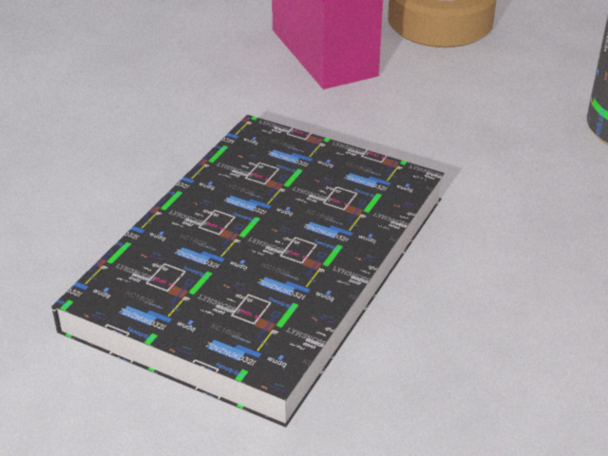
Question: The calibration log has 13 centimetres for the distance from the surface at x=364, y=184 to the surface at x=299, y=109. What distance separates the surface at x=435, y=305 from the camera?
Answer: Relative to the camera, the surface at x=435, y=305 sits at a depth of 61.2 centimetres.

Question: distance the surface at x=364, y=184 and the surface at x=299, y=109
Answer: Straight-line distance, the surface at x=364, y=184 to the surface at x=299, y=109: 13 centimetres.

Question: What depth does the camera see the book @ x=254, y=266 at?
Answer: The depth of the book @ x=254, y=266 is 60.5 centimetres.

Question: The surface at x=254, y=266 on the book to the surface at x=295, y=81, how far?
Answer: Measured point to point, the surface at x=254, y=266 on the book and the surface at x=295, y=81 are 24.2 centimetres apart.

